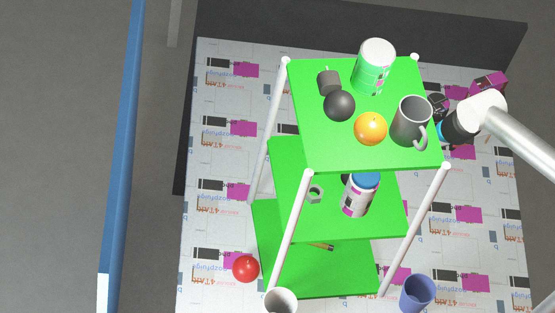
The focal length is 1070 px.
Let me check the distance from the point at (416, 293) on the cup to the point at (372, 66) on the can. ~72 centimetres
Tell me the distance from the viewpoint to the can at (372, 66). ~215 centimetres
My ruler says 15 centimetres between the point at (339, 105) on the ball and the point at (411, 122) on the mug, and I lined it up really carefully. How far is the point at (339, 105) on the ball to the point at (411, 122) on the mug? 15 centimetres
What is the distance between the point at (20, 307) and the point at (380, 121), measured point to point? ~172 centimetres
